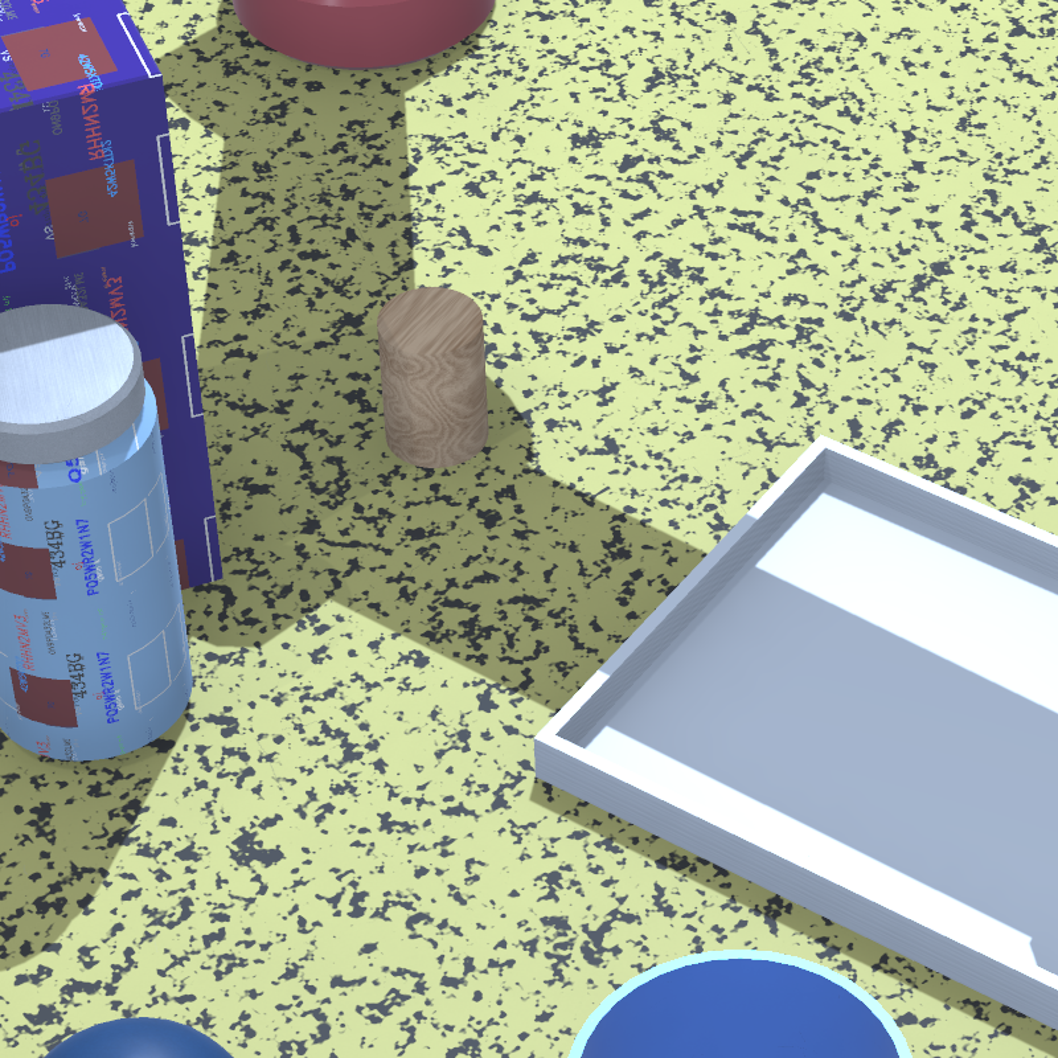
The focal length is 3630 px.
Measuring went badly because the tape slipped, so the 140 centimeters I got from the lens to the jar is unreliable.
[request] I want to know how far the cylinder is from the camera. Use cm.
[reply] 116.3 centimeters
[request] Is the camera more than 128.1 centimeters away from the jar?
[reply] no
